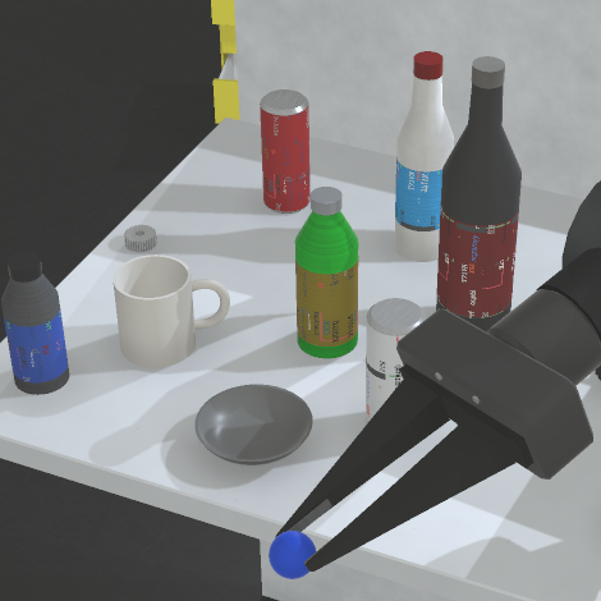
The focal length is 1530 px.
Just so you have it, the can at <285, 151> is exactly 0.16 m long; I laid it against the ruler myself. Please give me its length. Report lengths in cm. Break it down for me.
Real size ≈ 16.0 cm (as stated)
No estimate is needed, so the answer is 16.0 cm.
